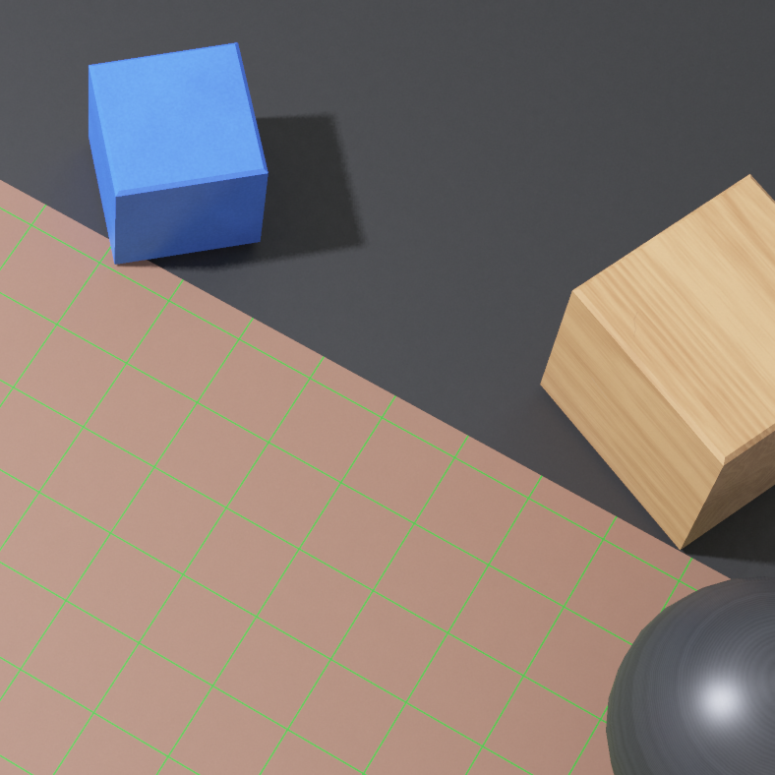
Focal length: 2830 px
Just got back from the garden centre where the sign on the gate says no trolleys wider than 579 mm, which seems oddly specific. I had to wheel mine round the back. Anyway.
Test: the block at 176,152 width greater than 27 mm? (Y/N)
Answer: Y
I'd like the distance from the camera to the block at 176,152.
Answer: About 673 mm from the camera.
